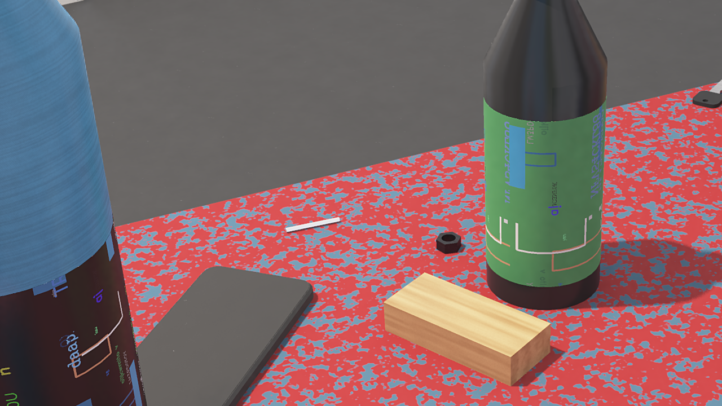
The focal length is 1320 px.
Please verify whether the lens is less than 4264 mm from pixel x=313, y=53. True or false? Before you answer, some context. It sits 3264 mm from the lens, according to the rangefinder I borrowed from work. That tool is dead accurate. True
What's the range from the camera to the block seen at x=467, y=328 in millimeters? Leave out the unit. 846
